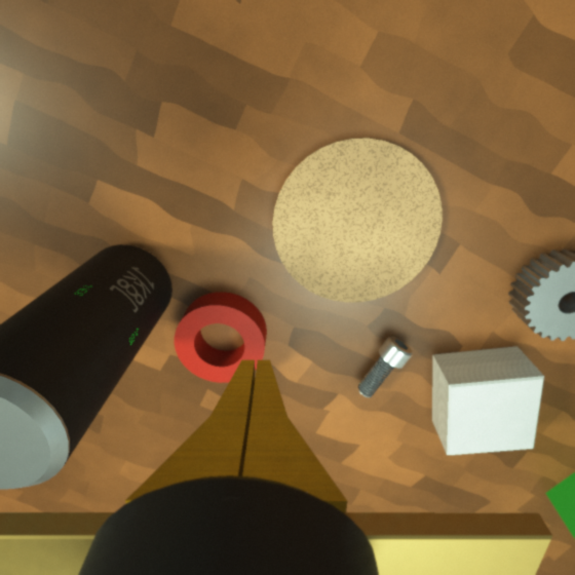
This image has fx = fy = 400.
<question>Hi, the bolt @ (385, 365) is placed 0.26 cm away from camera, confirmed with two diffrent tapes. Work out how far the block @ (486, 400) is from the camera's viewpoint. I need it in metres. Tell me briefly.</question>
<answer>0.245 m from the camera.</answer>
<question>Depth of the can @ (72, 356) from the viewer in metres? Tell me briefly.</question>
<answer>0.151 m or so.</answer>
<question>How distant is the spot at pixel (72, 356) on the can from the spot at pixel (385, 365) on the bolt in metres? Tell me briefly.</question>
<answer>0.183 m or so.</answer>
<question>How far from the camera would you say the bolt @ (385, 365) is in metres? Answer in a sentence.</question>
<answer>It looks closer to 0.261 m, so I'd double-check that 0.26 cm.</answer>
